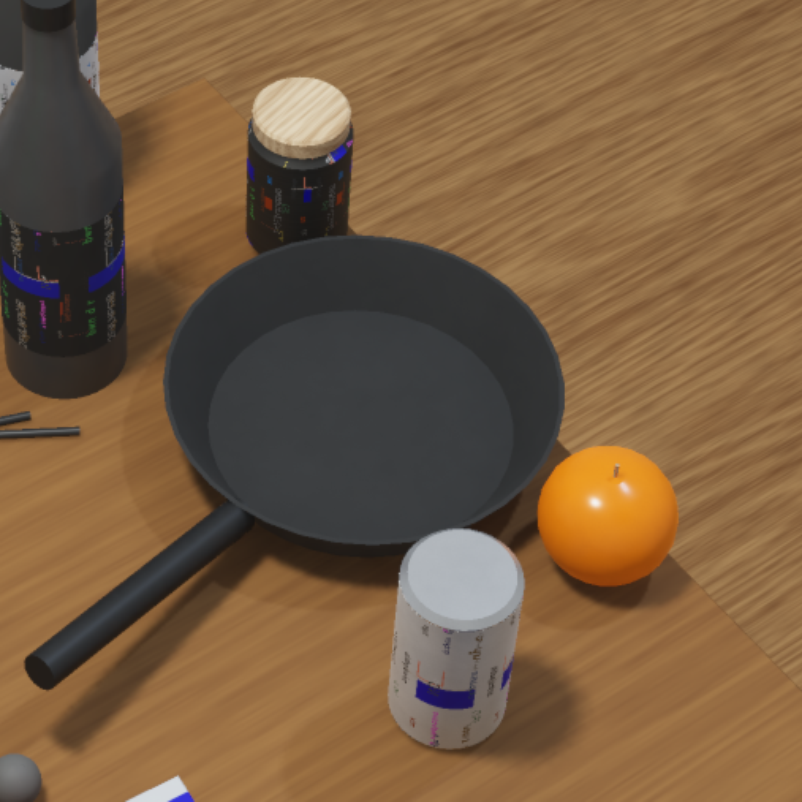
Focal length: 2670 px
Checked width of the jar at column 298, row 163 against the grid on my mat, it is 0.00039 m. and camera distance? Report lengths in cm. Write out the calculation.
0.00039 m can't be right, so I'll go by the picture.
Physical span ≈ 6.4 cm
Endpoints: (247, 165), (349, 167)
Span in the image = √((349 − 247)² + (167 − 165)²) = 102 px
Distance = focal length × physical span / span in the image = 2670 × 6.4 / 102 = 167.5 cm
